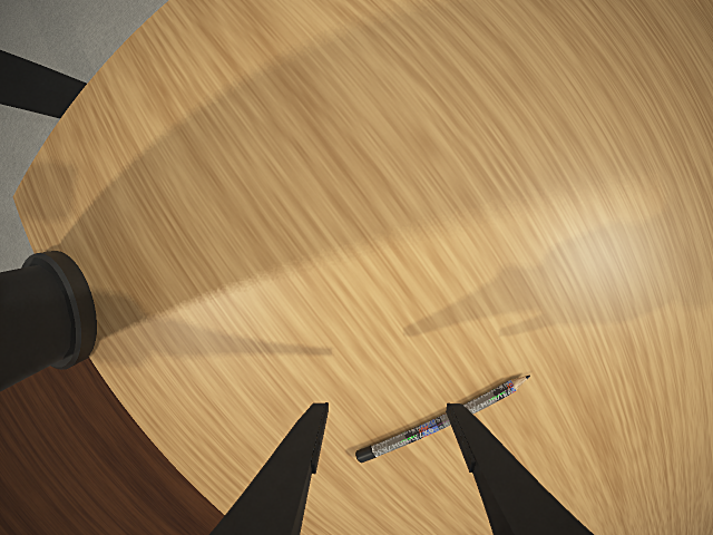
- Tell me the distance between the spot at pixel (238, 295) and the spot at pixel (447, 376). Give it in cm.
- 12.7 centimetres
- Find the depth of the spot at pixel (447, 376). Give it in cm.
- 18.7 centimetres
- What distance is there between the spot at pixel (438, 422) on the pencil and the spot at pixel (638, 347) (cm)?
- 15.2 centimetres
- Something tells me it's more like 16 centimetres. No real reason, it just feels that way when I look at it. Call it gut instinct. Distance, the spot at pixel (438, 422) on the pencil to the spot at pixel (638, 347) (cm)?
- 15.2 centimetres
